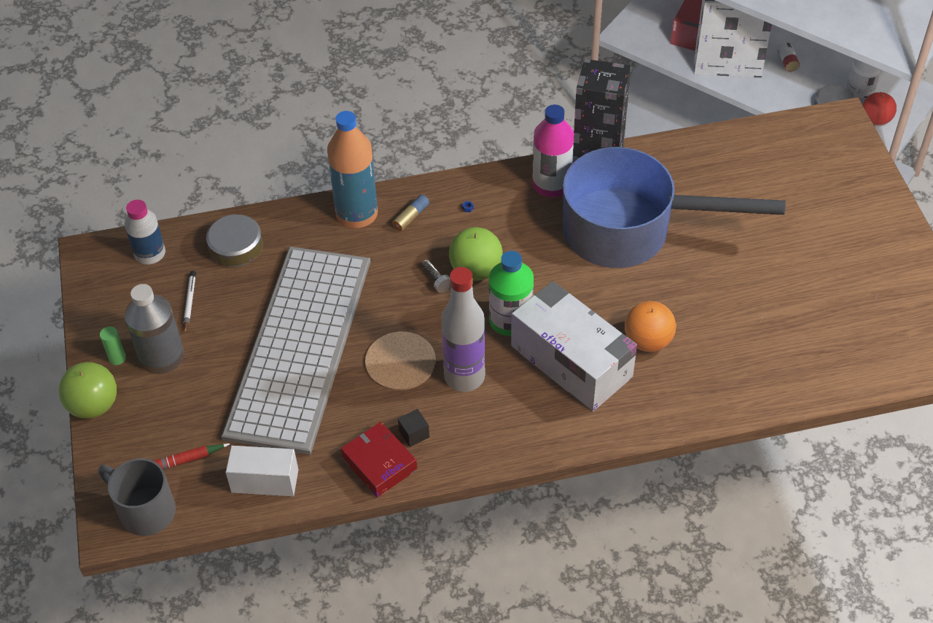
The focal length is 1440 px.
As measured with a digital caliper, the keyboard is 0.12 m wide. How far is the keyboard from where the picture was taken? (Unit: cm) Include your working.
True size ≈ 12.0 cm (from the question)
Opposite edges: (257, 337), (339, 362)
Size in pixels = √((339 − 257)² + (362 − 337)²) = 86 px
Depth = focal length × true size ÷ size in pixels = 1440 × 12.0 ÷ 86 = 200.9 cm
